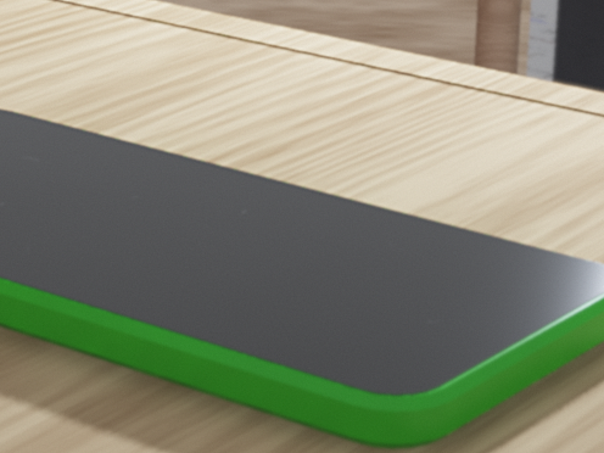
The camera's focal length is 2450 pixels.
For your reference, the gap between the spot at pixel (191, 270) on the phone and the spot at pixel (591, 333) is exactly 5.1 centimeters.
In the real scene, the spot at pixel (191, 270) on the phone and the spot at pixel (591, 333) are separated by 5.1 centimeters, point to point.
